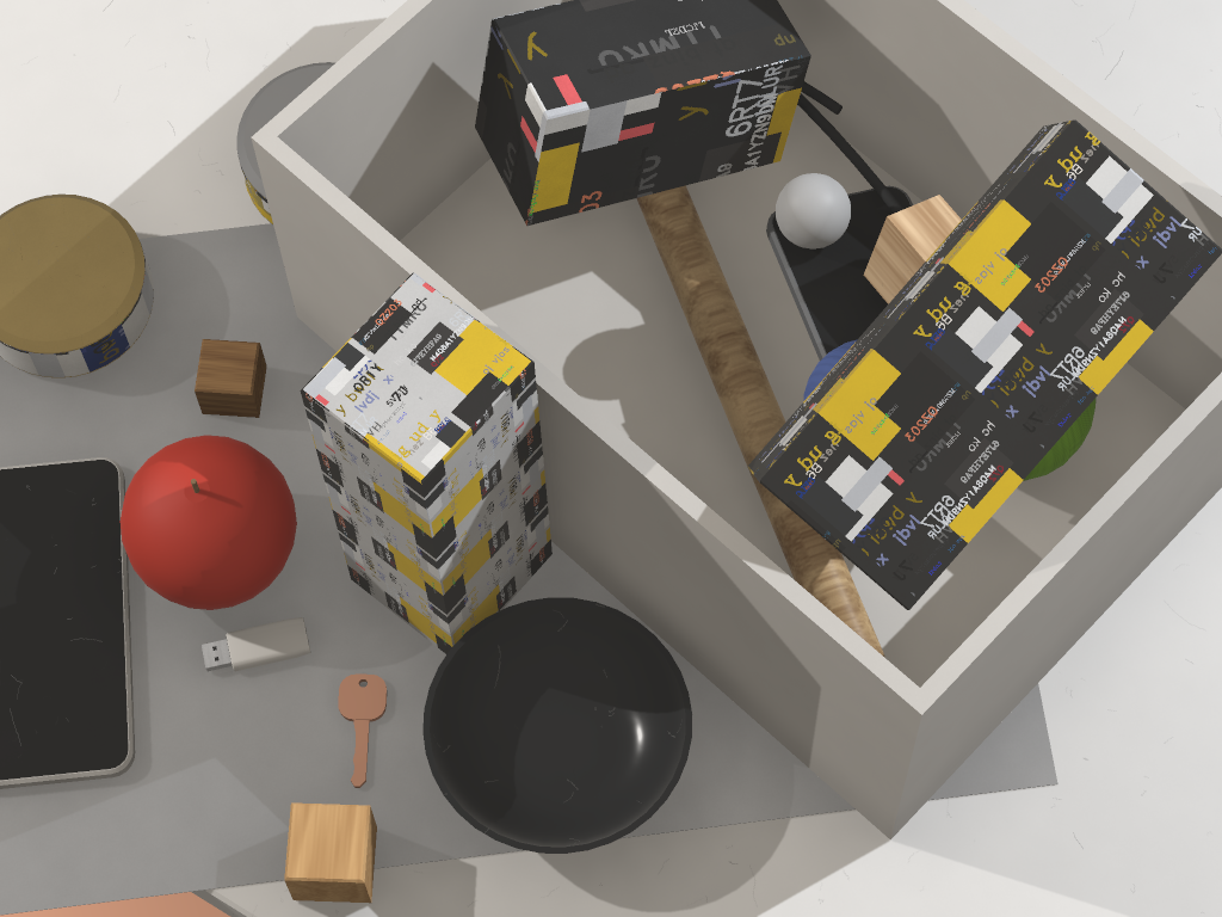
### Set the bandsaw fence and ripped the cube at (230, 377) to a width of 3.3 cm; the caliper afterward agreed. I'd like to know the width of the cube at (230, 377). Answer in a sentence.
The span of the cube at (230, 377) from edge to edge is 3.3 cm.

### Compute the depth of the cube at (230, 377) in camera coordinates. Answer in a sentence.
Relative to the camera, the cube at (230, 377) sits at a depth of 143 cm.

